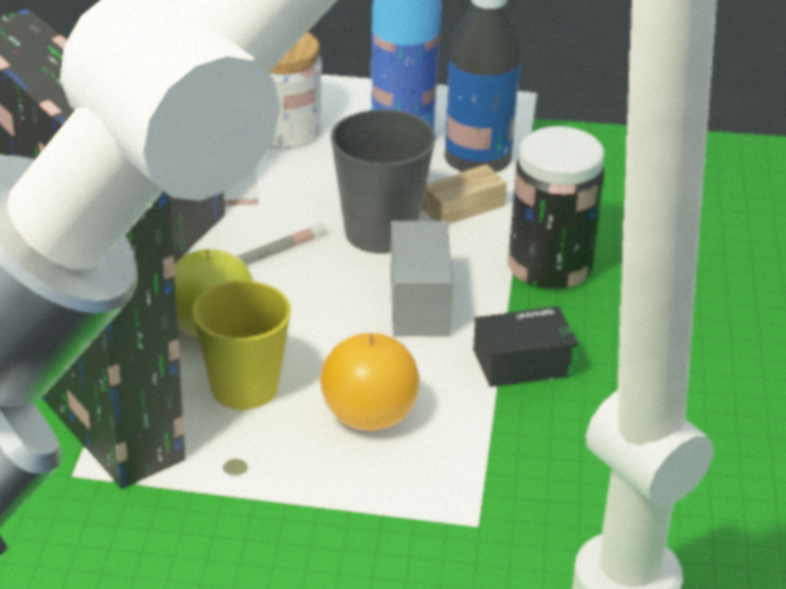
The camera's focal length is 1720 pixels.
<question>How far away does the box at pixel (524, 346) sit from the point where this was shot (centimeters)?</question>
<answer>I'd estimate 131 centimetres.</answer>
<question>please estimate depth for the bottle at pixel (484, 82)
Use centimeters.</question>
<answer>150 centimetres from the camera.</answer>
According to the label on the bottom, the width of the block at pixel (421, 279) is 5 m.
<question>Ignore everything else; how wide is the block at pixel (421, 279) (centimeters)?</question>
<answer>That 5 m doesn't fit this picture. I'd estimate 5 centimetres.</answer>
